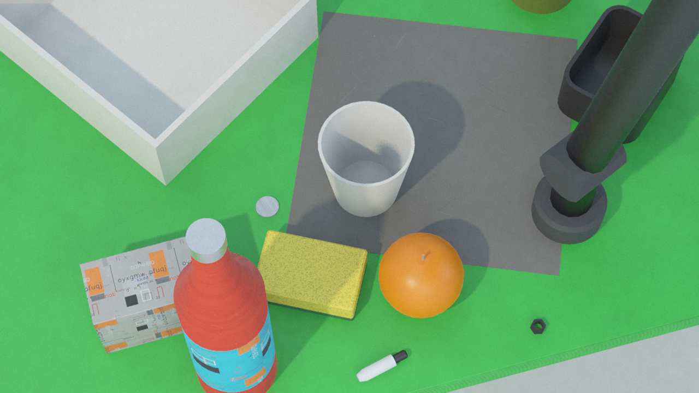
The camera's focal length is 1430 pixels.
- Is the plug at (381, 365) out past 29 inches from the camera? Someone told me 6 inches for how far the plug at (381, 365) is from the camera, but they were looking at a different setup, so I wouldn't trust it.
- yes
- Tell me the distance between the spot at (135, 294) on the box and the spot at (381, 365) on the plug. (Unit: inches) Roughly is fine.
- around 9 inches
